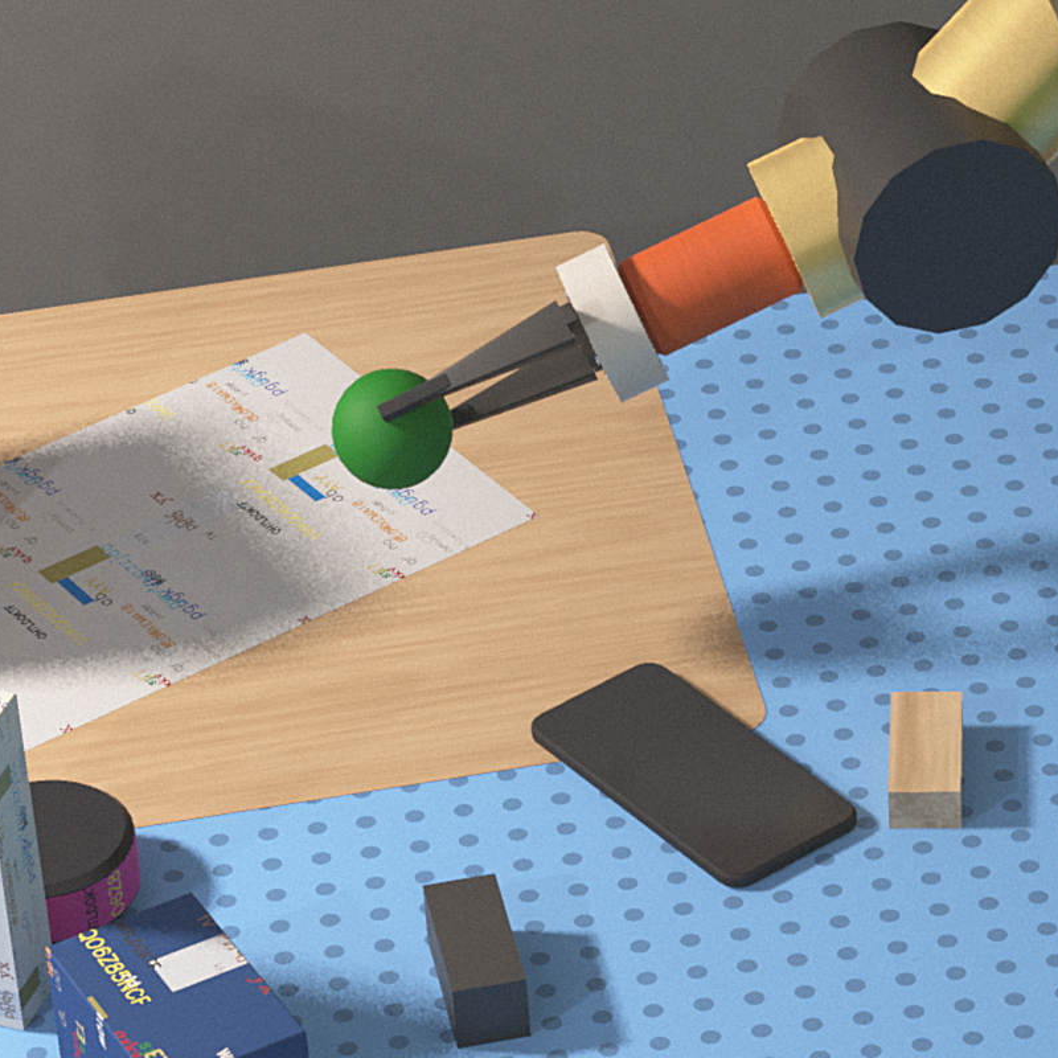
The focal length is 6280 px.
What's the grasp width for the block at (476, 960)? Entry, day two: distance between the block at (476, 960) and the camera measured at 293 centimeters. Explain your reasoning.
Depth = 293.0 cm (given)
Opposite edges: (437, 971), (517, 949)
Size in pixels = sqrt((517 - 437)**2 + (971 - 949)**2) = 83 px
Physical size = depth * size in pixels / focal length = 293.0 * 83 / 6280 = 3.9 cm
